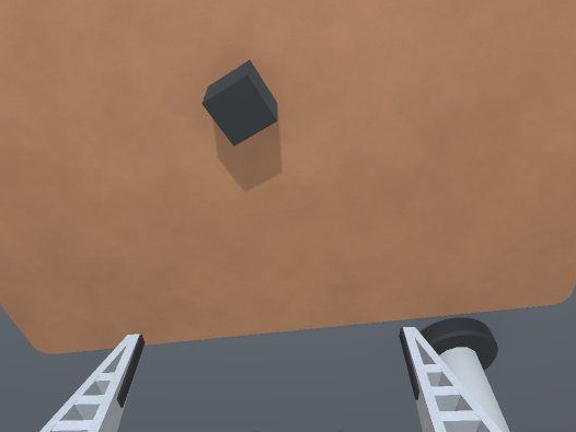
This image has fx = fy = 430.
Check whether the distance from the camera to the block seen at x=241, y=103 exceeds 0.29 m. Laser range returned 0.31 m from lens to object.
Yes
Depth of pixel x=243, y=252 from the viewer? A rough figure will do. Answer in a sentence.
The distance between the lens and pixel x=243, y=252 is 0.44 m.
